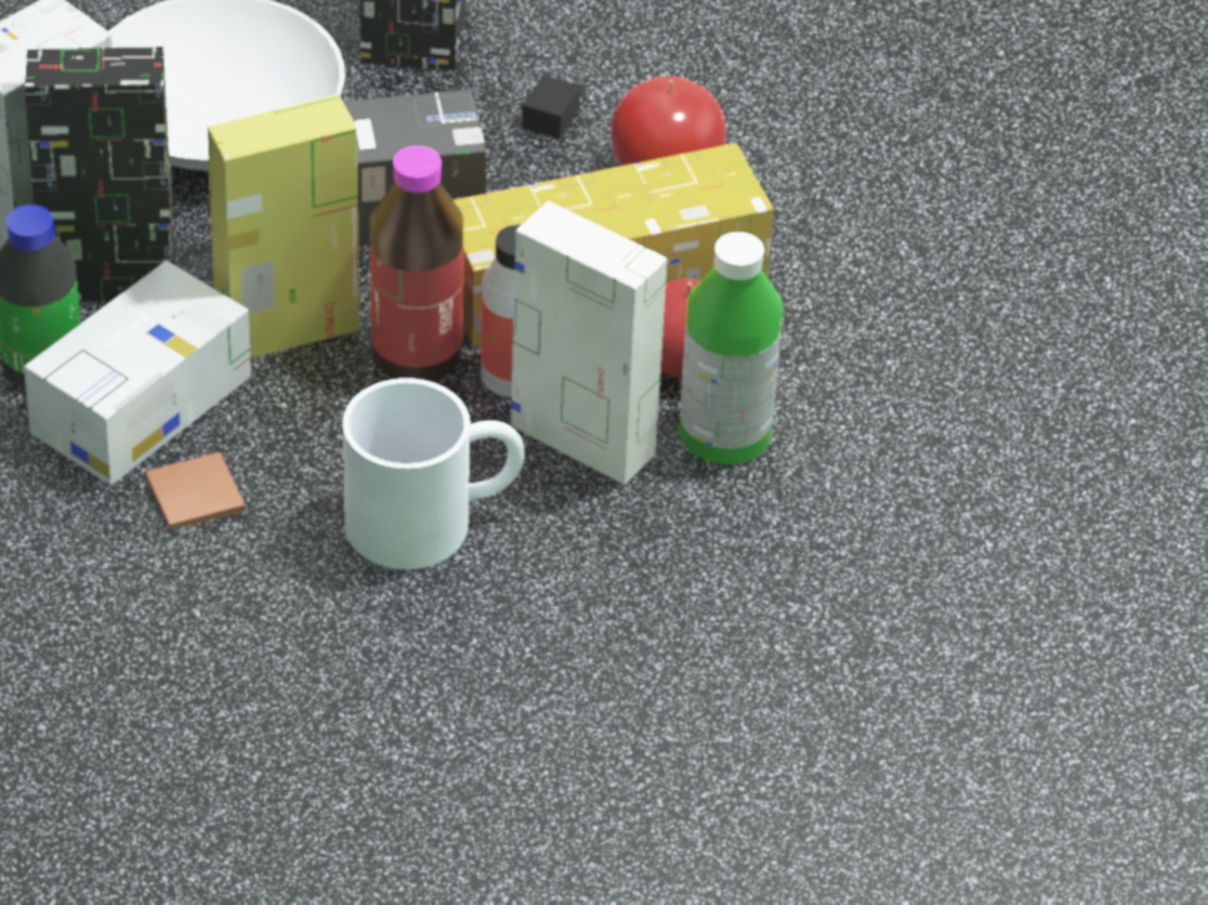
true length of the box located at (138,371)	15 centimetres.
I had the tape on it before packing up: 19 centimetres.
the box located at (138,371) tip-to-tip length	19 centimetres.
